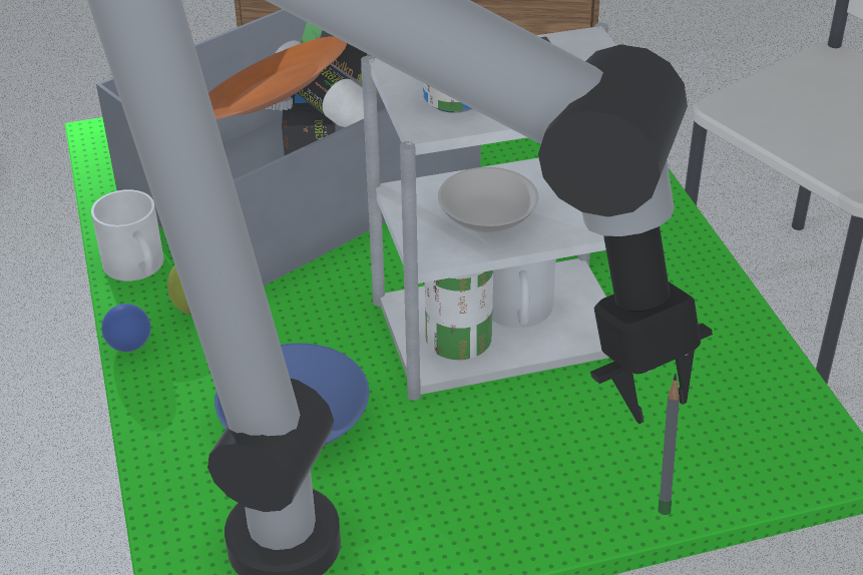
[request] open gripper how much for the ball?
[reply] 0.055 metres.
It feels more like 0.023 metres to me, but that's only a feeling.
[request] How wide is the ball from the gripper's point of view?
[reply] 0.055 metres.
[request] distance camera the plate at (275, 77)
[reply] 1.84 metres.
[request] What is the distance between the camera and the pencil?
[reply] 1.132 metres.
